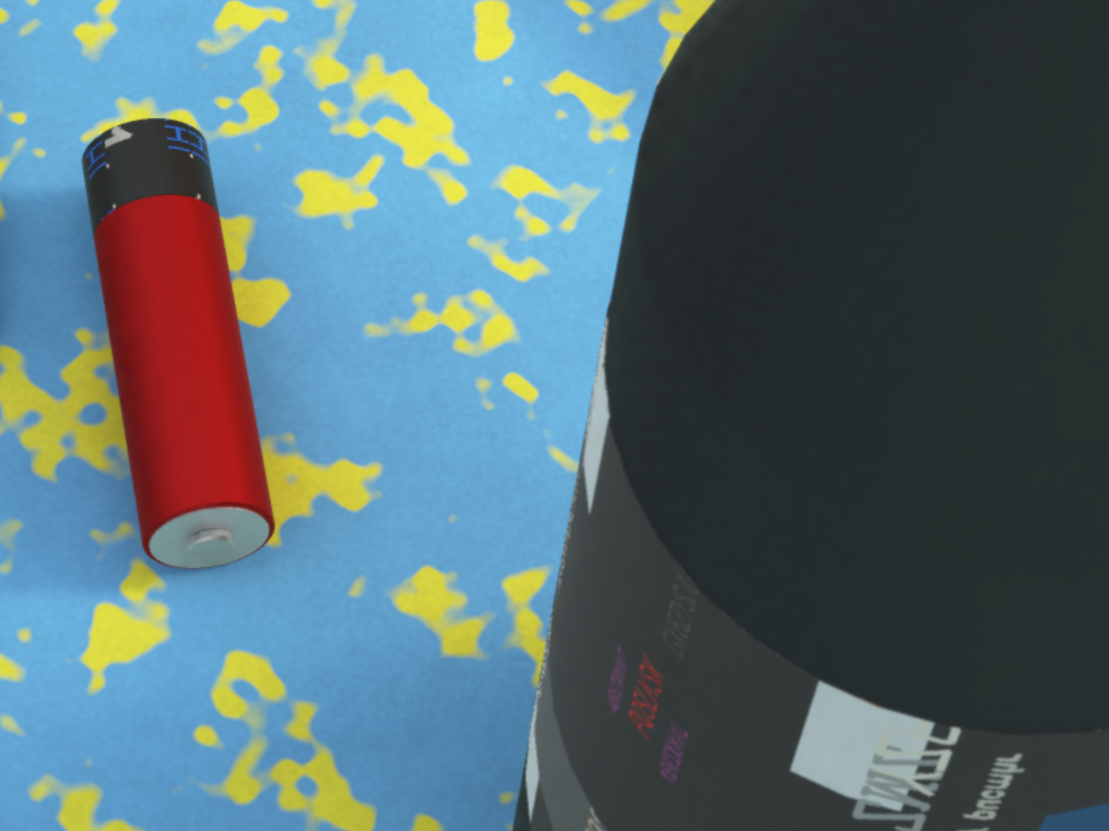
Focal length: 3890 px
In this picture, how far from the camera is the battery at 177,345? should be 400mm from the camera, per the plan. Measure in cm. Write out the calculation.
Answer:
Real span ≈ 1.4 cm
Opposite edges: (112, 353), (239, 332)
Apparent span = √((239 - 112)² + (353 - 332)²) = 129 px
Distance = focal length · real span / apparent span = 3890 · 1.4 / 129 = 42.2 cm
